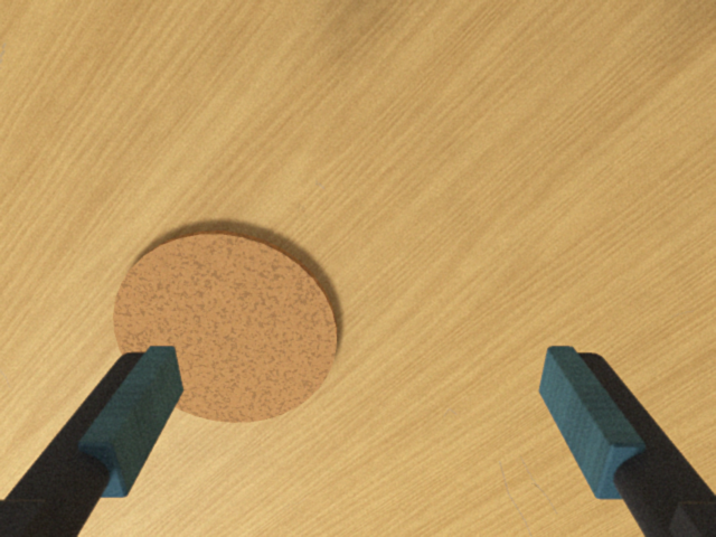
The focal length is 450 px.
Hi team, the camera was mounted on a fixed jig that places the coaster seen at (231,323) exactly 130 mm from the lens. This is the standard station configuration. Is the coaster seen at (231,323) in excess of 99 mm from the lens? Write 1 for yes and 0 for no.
1

